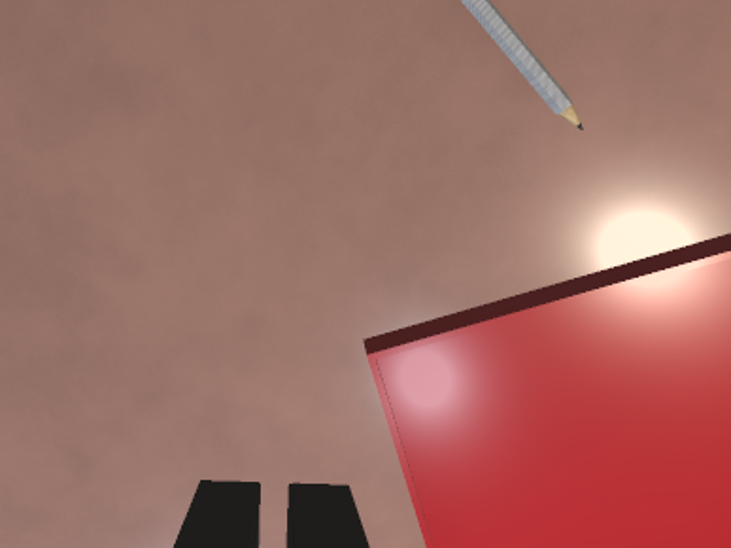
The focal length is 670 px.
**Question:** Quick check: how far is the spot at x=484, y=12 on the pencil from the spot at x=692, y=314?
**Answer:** Close to 189 millimetres.

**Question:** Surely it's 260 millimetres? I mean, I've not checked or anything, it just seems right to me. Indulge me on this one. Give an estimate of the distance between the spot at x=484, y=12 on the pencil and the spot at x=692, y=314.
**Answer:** It's about 189 millimetres.

